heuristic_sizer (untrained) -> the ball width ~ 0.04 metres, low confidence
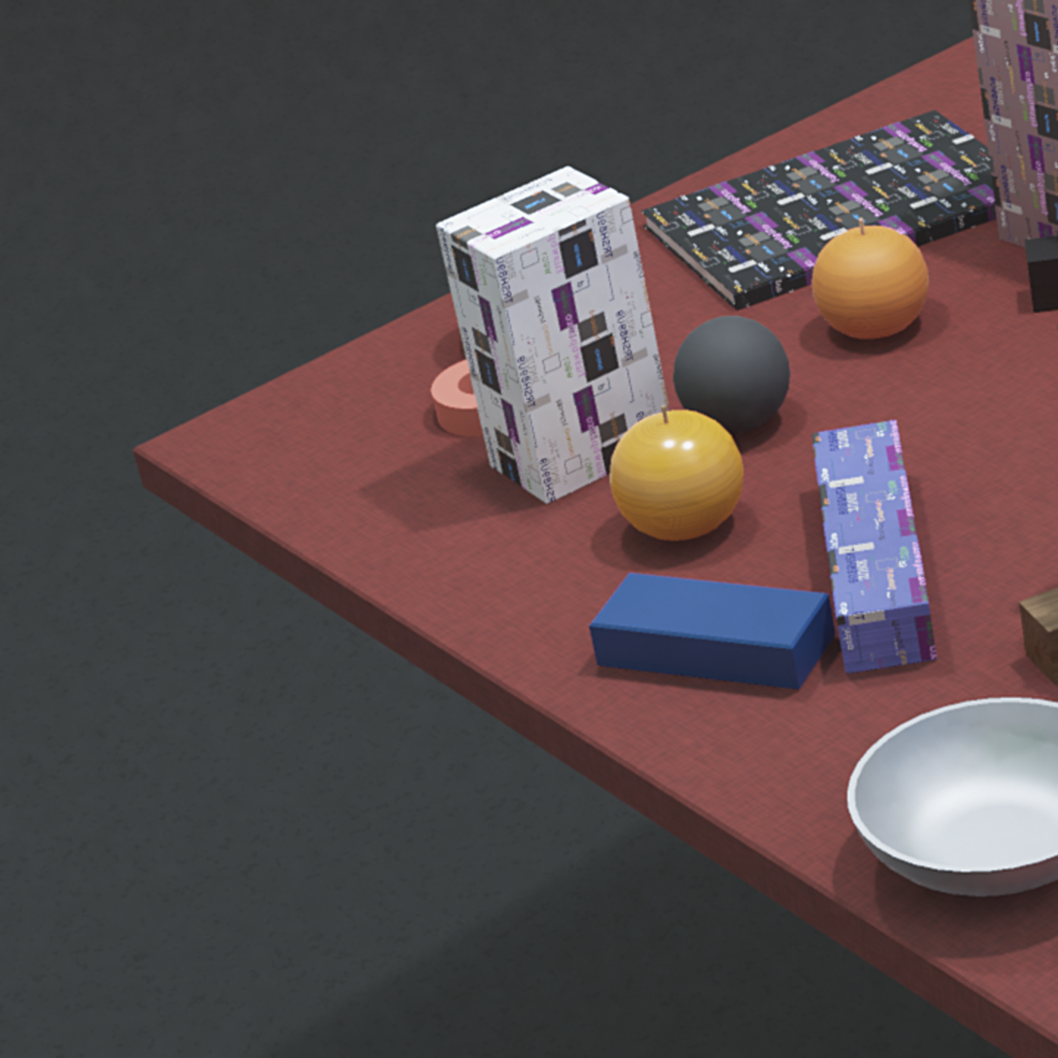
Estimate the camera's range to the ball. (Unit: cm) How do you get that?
Actual size ≈ 6.5 cm
Opposite edges: (681, 345), (784, 398)
Size in the image = √((784 - 681)² + (398 - 345)²) = 116 px
Focal length ≈ 3310 px
Depth = focal length · actual size / size in the image = 3310 · 6.5 / 116 = 185.5 cm
